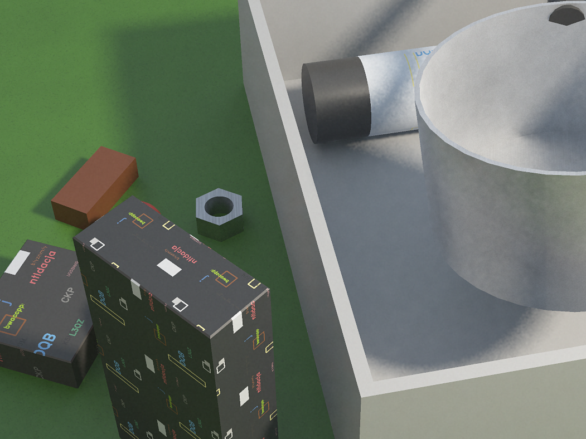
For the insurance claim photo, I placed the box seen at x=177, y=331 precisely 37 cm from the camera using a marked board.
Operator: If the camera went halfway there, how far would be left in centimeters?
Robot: 18.5 centimeters.
